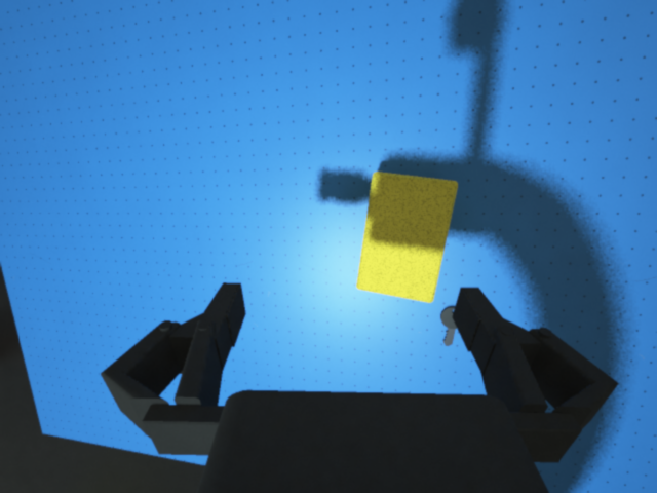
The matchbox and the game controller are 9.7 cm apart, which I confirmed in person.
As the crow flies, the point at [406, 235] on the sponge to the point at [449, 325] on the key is 10 cm.
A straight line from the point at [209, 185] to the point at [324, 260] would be 14 cm long.
